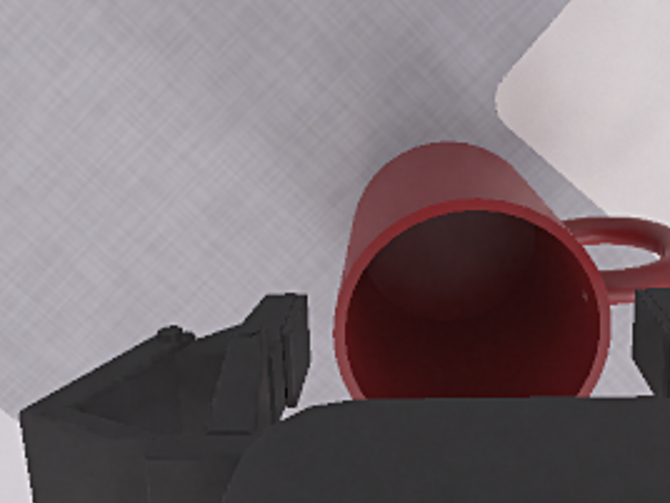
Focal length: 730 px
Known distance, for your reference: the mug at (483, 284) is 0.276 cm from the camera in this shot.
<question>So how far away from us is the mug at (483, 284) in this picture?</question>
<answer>0.276 cm can't be right. It looks like about 0.276 meters.</answer>
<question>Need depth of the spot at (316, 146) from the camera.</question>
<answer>Depth: 0.27 meters.</answer>
